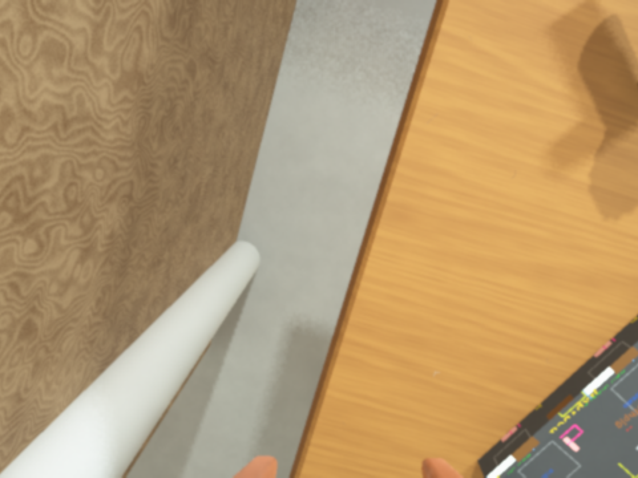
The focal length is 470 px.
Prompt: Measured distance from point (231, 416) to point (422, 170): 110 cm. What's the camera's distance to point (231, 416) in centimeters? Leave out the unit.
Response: 114.5

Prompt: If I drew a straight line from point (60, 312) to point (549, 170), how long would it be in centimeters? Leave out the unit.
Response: 34.1

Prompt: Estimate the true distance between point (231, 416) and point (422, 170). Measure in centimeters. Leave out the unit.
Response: 110

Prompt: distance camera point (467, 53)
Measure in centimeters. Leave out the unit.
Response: 16.2

